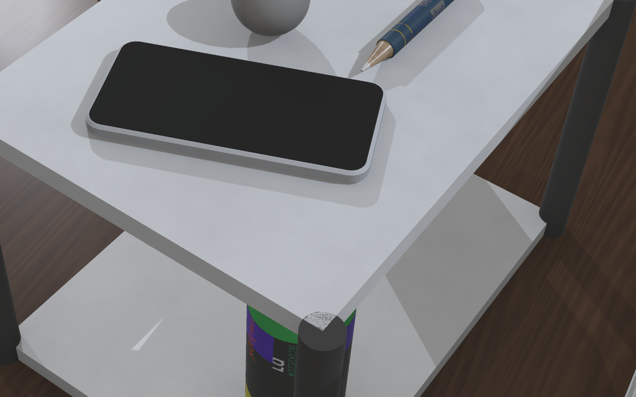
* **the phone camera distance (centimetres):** 58
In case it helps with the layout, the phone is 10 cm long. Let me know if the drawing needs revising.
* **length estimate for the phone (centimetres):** 10
